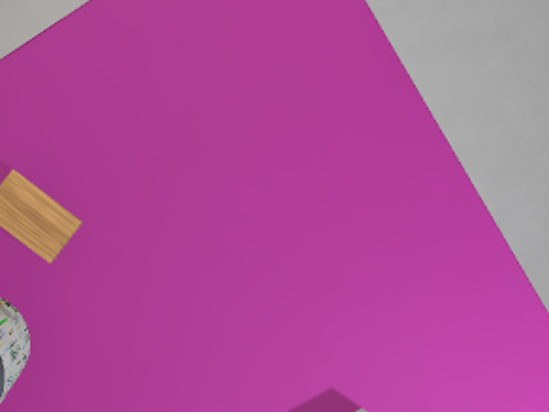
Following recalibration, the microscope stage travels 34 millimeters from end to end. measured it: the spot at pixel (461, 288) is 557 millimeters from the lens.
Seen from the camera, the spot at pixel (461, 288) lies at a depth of 557 millimeters.
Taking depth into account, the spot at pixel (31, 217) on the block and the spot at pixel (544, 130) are 1397 millimeters apart.
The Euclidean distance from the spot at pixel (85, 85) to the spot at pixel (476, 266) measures 370 millimeters.
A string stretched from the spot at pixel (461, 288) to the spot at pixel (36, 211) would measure 371 millimeters.
